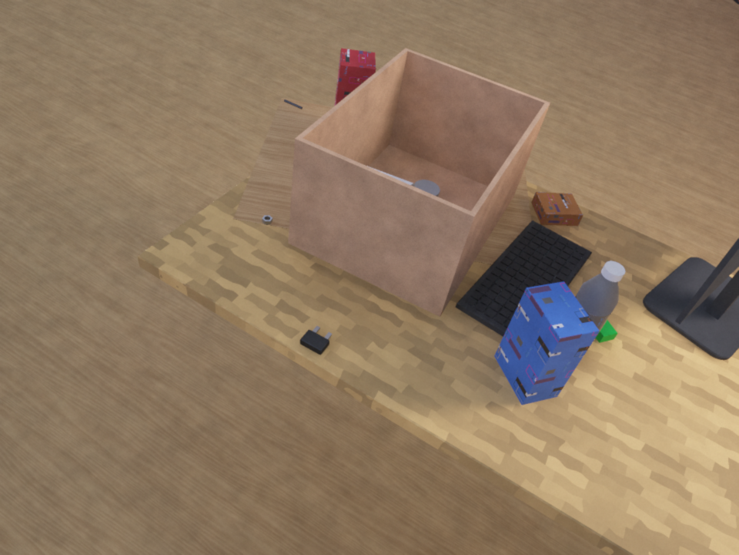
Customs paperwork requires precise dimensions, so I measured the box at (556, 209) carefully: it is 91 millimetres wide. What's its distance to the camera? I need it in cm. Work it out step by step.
True size = 9.1 cm (as stated)
Edge pixels: (533, 208), (579, 209)
Apparent size = √((579 − 533)² + (209 − 208)²) = 46 px
Focal length ≈ 620 px
Depth = focal length × true size ÷ apparent size = 620 × 9.1 ÷ 46 = 122.7 cm
